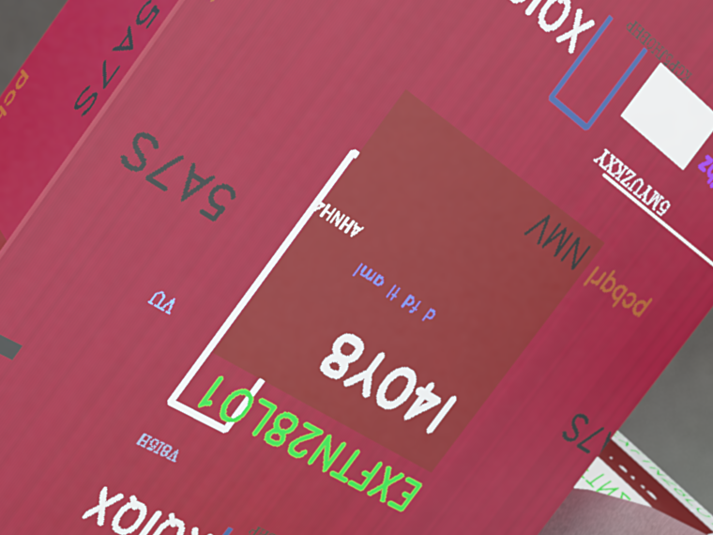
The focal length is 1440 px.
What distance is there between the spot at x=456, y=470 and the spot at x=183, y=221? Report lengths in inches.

~4.8 inches.

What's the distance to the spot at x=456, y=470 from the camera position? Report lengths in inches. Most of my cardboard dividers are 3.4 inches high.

~16.2 inches.

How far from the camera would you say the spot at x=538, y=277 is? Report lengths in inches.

~15.5 inches.

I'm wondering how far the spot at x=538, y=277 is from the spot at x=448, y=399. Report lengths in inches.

~1.6 inches.

